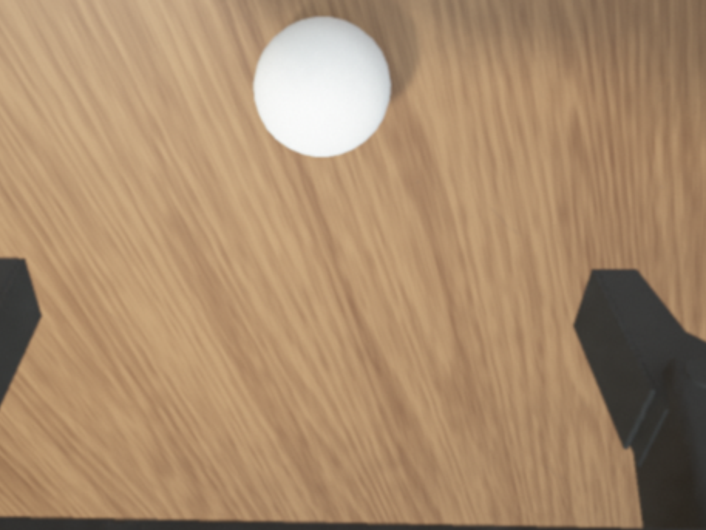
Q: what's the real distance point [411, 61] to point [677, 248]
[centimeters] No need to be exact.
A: Estimated: 13 centimeters.
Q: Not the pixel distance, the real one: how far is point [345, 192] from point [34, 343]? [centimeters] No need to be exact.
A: Roughly 15 centimeters in a straight line.
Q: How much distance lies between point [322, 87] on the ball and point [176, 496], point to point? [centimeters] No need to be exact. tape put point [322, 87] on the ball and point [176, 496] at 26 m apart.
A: About 26 centimeters, going by the photo. Is 26 m a typo?
